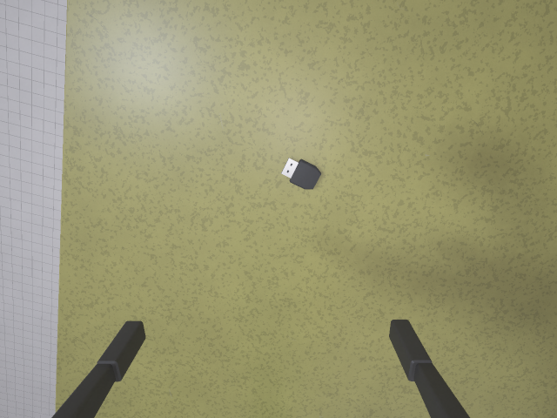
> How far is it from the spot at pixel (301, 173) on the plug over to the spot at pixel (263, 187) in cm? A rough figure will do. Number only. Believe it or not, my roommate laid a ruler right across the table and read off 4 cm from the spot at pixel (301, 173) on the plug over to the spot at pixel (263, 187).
4
